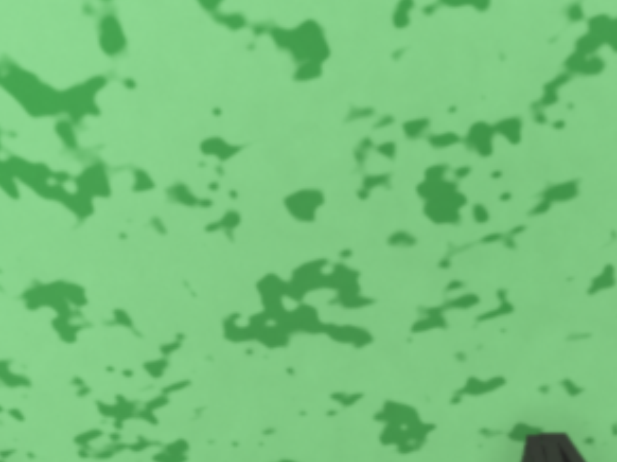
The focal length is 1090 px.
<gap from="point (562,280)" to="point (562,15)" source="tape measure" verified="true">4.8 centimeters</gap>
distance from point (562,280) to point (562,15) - 4.8 centimeters
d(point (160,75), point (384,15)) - 3.2 centimeters
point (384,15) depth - 14.9 centimeters
